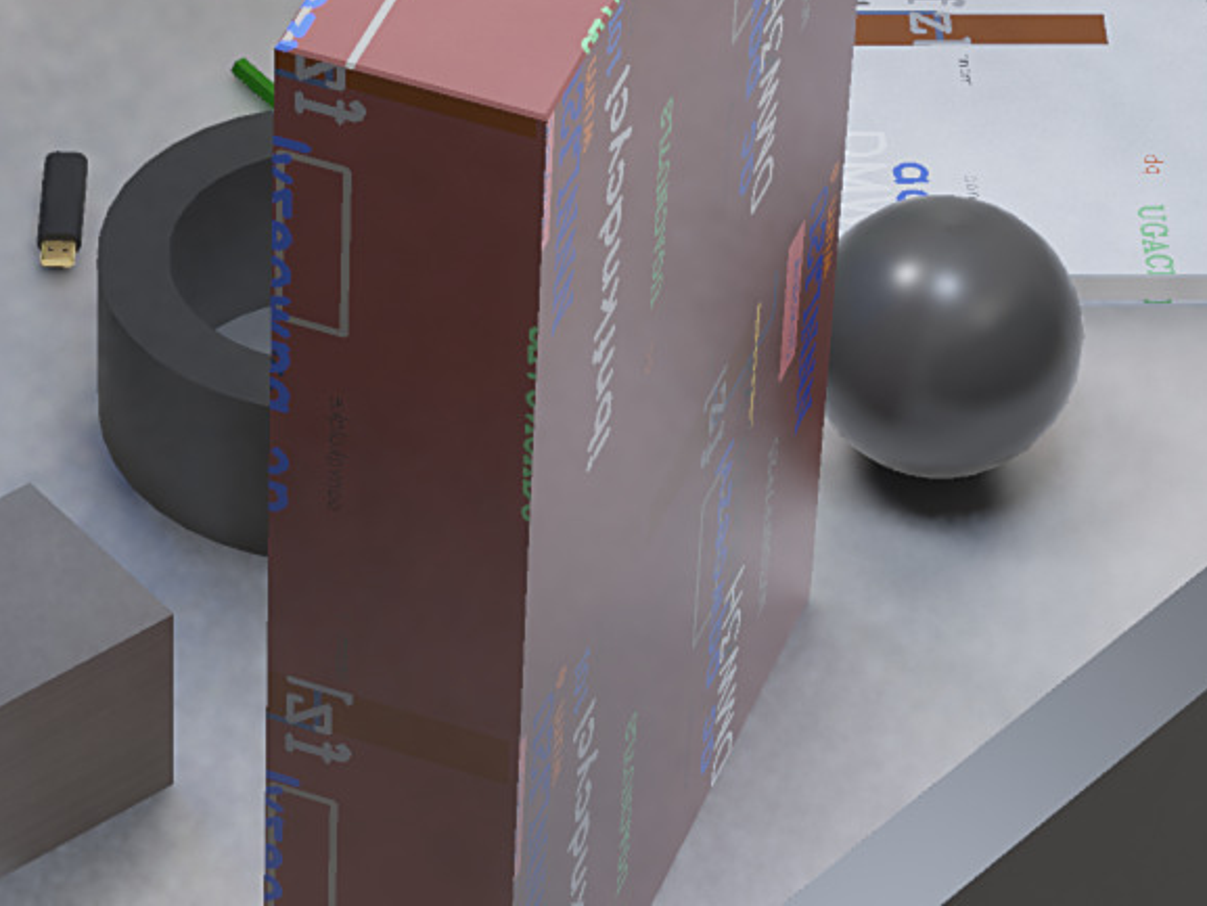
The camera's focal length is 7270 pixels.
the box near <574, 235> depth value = 1.4 metres.
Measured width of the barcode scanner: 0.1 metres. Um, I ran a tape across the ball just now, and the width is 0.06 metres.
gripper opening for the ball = 0.06 metres.
